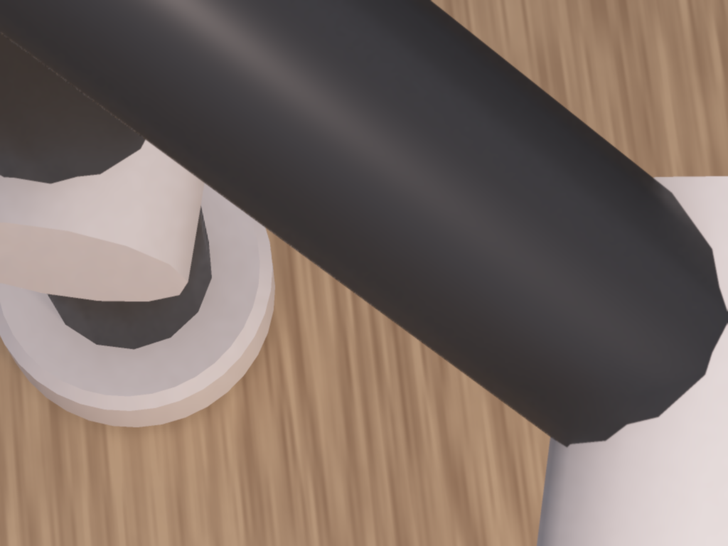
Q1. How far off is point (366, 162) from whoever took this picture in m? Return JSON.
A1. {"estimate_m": 0.46}

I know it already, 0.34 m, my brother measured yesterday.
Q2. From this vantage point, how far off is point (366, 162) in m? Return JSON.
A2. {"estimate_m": 0.34}

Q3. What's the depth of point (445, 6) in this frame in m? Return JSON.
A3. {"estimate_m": 0.646}

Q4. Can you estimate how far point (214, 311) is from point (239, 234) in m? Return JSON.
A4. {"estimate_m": 0.02}

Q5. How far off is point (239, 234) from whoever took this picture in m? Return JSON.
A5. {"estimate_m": 0.602}

